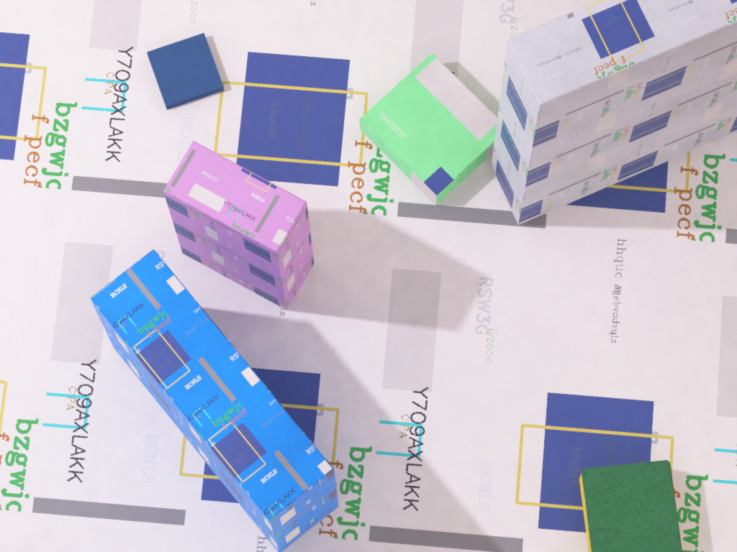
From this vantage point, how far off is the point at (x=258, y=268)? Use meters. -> The range from the camera to the point at (x=258, y=268) is 1.81 metres.
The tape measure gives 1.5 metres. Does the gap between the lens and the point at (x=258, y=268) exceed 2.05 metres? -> no
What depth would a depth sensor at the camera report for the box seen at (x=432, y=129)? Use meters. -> The range from the camera to the box seen at (x=432, y=129) is 1.57 metres.
